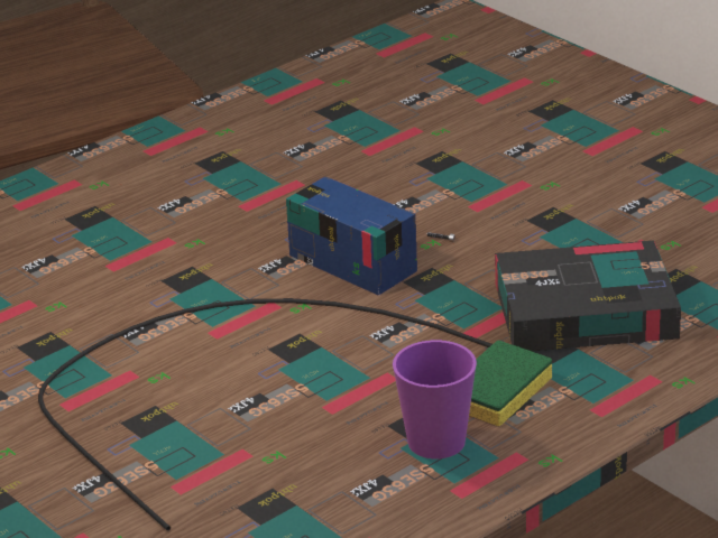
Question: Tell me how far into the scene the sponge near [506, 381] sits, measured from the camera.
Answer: 7.2 ft

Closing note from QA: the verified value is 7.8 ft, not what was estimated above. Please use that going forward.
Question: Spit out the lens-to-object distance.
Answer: 7.8 ft

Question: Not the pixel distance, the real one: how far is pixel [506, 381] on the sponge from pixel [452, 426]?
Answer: 0.4 ft

